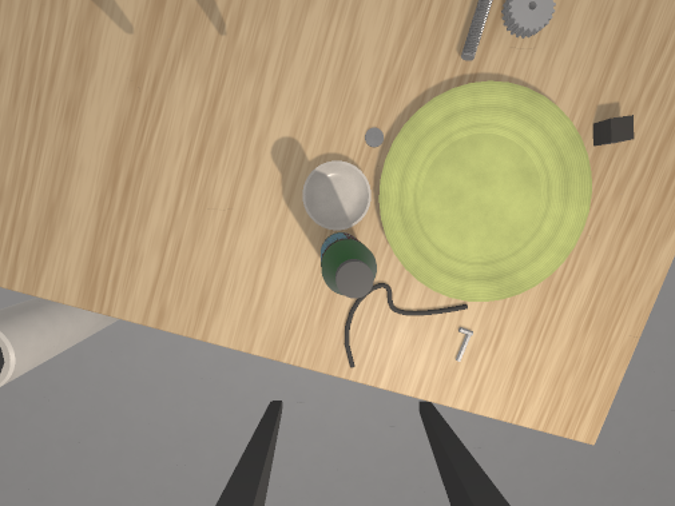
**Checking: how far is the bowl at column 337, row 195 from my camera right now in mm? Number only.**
430

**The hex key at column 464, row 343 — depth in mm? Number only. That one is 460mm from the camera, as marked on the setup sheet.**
460

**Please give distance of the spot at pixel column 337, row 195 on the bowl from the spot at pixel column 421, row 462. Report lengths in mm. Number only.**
1249

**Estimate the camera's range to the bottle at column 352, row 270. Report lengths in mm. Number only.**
275

